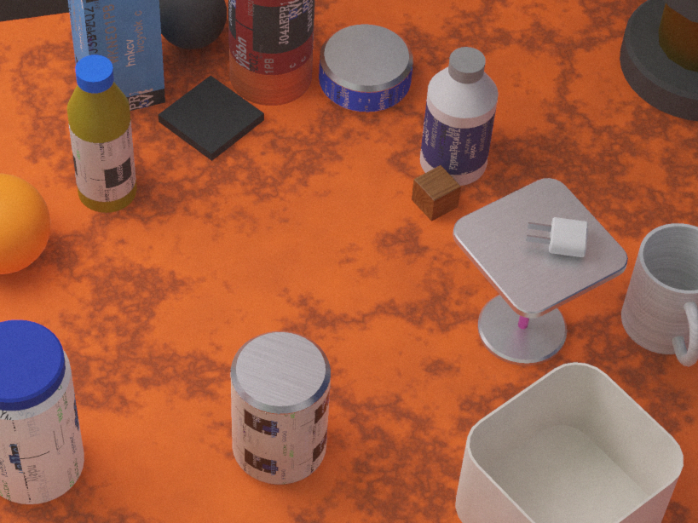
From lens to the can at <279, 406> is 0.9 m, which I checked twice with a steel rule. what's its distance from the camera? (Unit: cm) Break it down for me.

Depth ≈ 90.0 cm (as stated)
Answer: 90.0 cm
